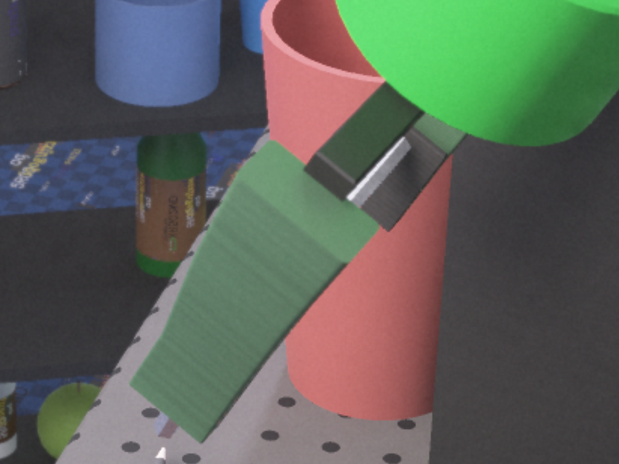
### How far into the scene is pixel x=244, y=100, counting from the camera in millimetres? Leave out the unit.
1770

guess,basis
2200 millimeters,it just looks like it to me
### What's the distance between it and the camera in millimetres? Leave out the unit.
1770

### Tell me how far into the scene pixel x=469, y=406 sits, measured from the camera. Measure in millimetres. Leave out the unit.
649

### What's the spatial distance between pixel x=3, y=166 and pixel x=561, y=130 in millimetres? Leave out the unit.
2090

